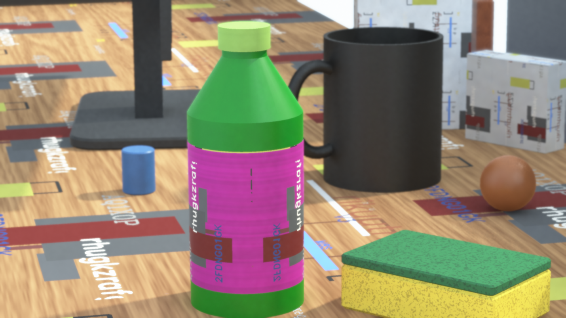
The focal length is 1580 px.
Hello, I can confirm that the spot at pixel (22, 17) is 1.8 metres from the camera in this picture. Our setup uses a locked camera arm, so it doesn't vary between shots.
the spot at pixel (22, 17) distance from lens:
1.8 metres
